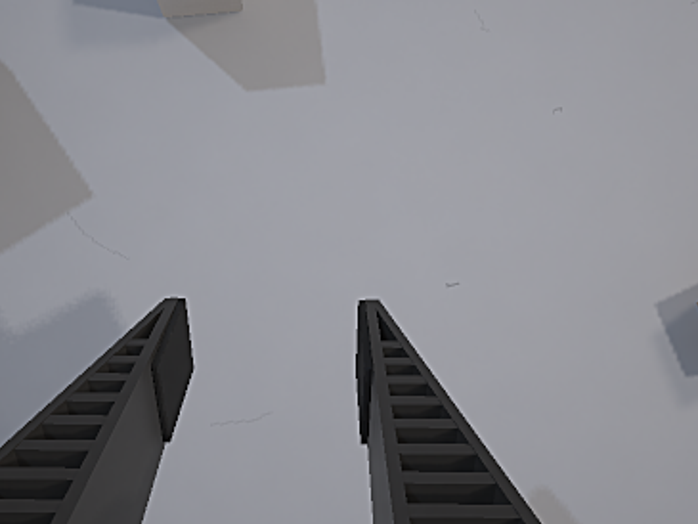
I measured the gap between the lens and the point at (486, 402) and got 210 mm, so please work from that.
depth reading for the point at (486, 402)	210 mm
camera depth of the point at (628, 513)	217 mm
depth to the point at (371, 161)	206 mm
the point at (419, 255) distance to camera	208 mm
